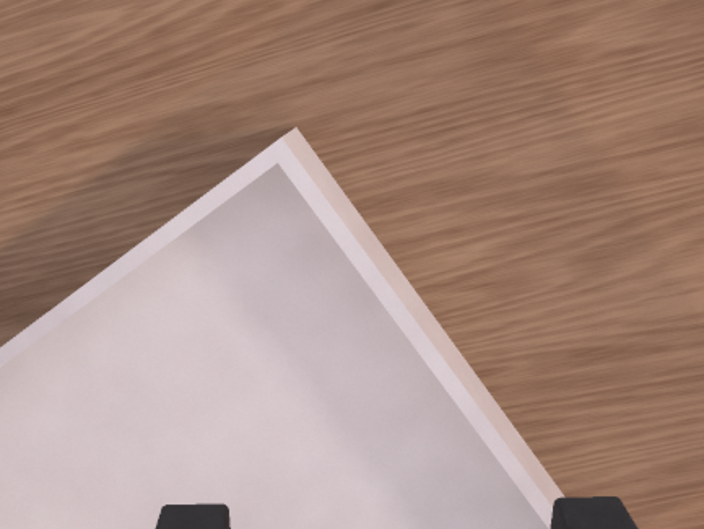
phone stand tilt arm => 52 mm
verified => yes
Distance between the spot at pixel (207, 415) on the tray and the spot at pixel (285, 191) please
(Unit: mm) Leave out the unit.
112
